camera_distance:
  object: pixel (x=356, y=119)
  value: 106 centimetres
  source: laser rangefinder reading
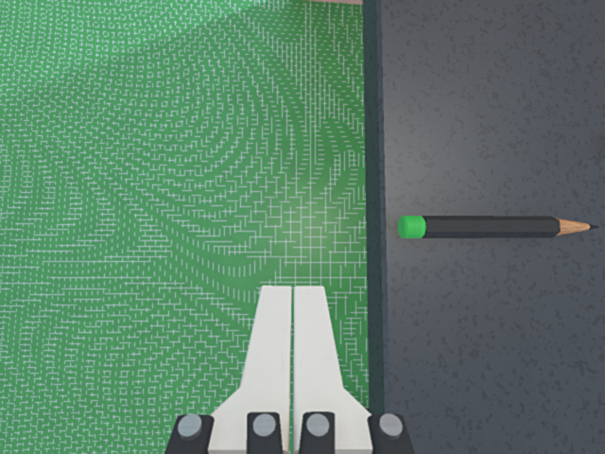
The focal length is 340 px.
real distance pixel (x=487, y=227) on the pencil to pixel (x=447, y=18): 12 centimetres
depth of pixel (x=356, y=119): 106 centimetres
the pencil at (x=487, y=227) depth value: 18 centimetres
